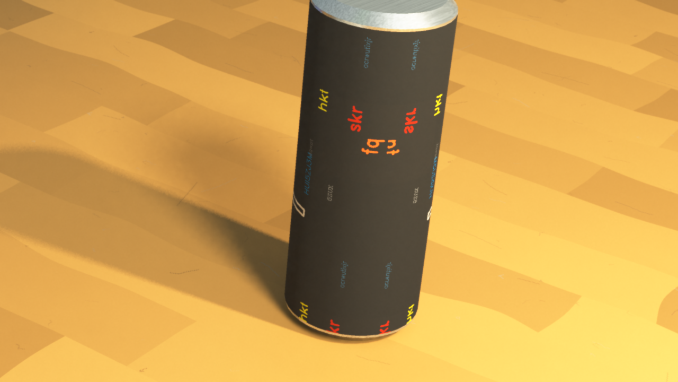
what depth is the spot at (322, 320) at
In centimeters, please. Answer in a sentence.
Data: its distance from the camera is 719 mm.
No need to estimate: it's 71.9 centimeters.
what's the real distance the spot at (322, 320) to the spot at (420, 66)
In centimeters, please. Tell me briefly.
Straight line: 14.1 centimeters.
